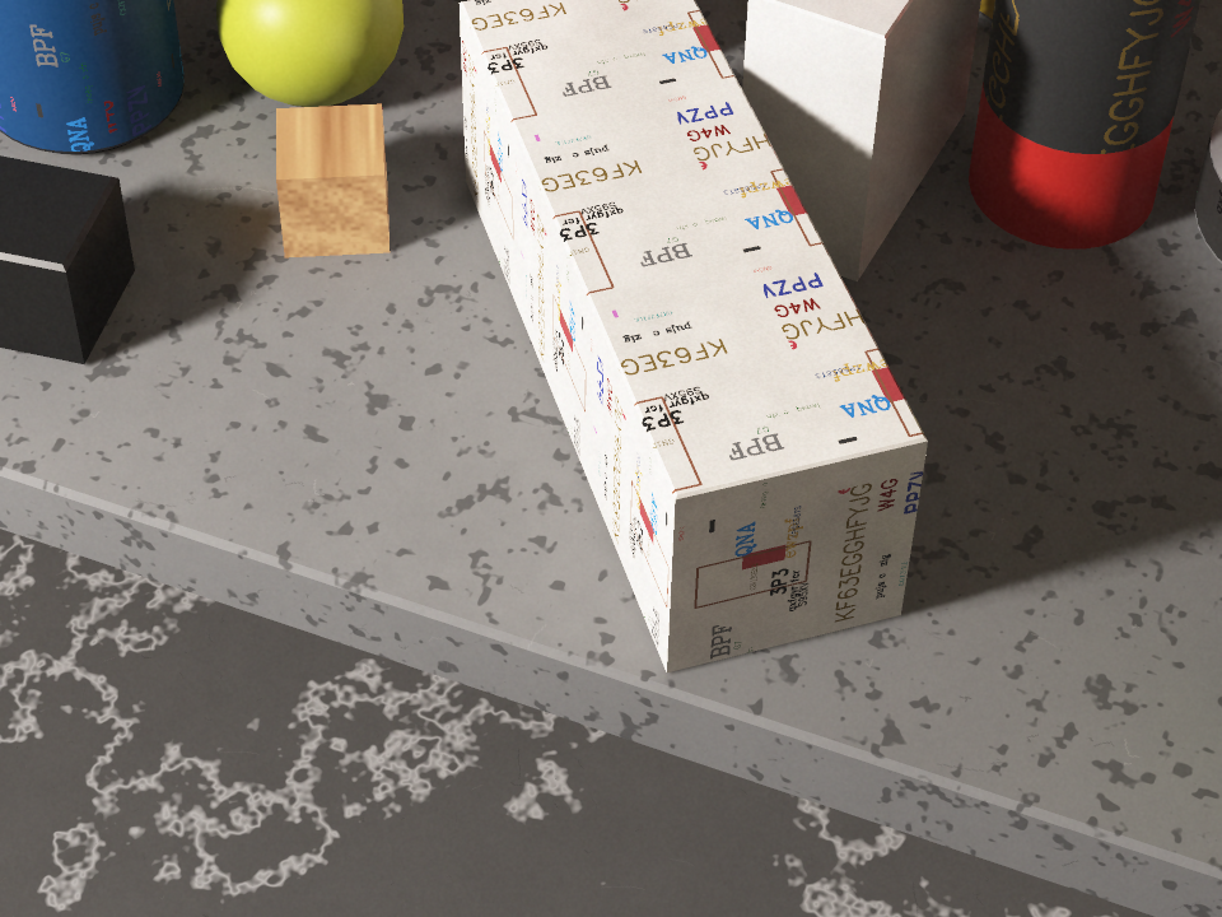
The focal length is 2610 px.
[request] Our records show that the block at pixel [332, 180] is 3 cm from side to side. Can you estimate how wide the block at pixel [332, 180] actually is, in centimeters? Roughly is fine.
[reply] 3 cm
